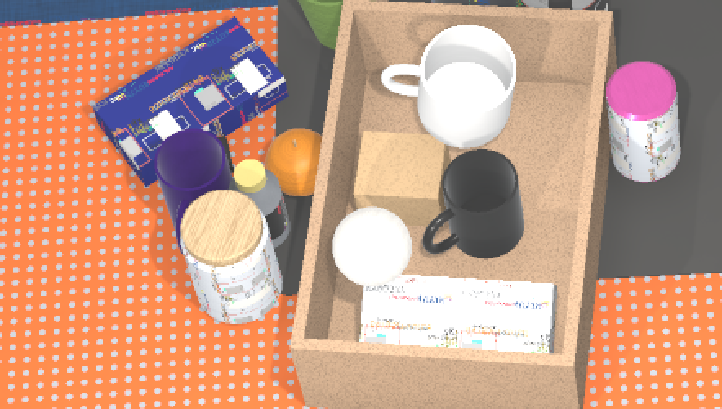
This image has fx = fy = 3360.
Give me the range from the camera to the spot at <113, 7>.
Approx. 4.57 m.
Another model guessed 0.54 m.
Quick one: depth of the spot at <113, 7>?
Approx. 4.57 m.
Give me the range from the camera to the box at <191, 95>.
Approx. 3.31 m.
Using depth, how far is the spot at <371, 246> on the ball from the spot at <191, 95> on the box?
Approx. 0.32 m.
